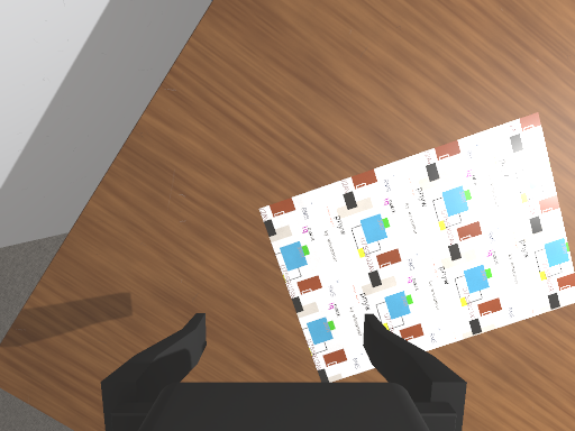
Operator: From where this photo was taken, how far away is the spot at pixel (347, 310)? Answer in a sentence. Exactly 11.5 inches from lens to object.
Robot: The z-distance from the camera to the spot at pixel (347, 310) is 11.5 inches.
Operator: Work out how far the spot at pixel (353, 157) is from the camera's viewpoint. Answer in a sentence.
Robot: Relative to the camera, the spot at pixel (353, 157) sits at a depth of 10.8 inches.
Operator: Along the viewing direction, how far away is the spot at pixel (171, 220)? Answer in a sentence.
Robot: The distance from the camera to the spot at pixel (171, 220) is 11 inches.
